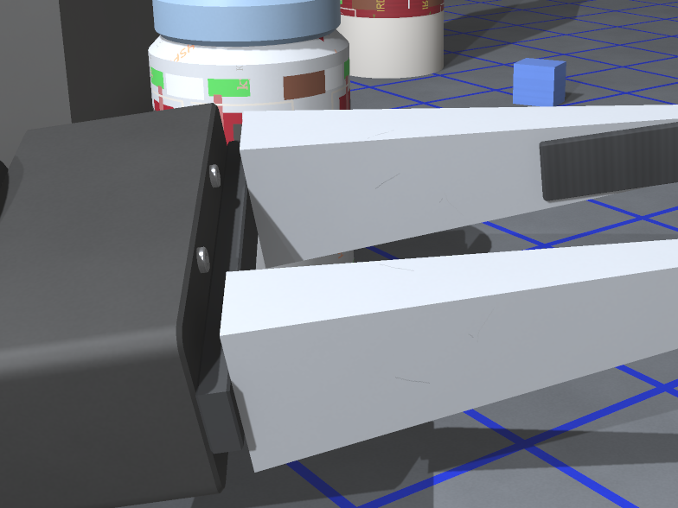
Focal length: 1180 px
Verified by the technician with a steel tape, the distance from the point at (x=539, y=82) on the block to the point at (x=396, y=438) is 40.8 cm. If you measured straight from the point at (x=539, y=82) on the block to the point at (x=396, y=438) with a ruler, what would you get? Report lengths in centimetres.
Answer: 40.8 cm
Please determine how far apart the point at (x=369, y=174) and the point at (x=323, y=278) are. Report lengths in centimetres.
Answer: 5.6 cm
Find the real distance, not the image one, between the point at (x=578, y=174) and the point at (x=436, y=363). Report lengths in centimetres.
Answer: 7.3 cm
